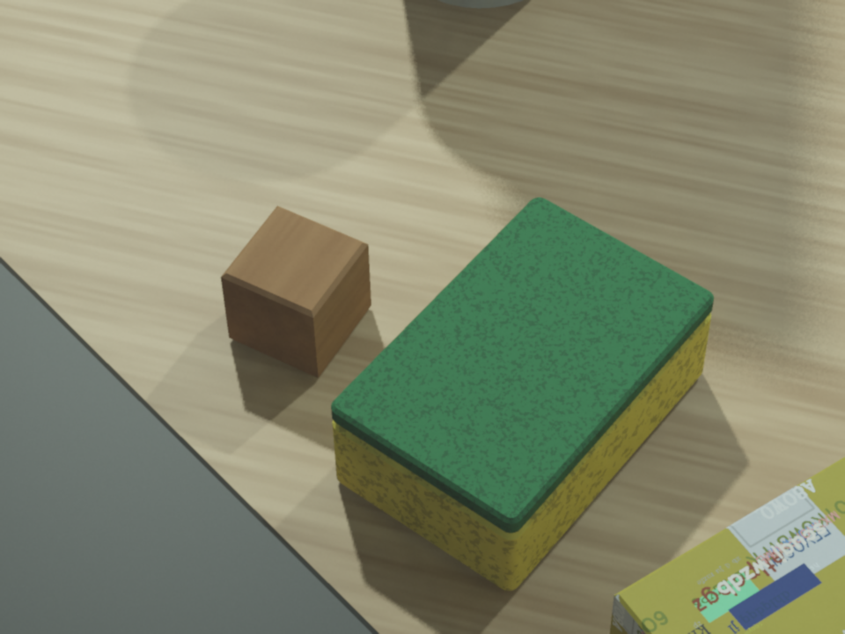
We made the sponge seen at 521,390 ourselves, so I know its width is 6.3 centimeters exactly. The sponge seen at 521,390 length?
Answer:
It's 9.2 centimeters long.
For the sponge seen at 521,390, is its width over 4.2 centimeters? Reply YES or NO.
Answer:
YES.
